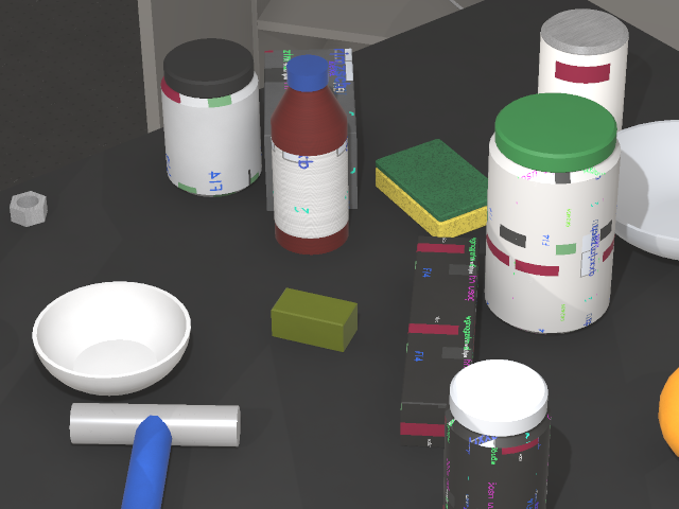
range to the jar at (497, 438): 1.27 m
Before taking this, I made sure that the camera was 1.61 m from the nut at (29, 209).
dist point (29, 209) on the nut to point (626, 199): 0.45 m
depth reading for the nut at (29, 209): 1.61 m
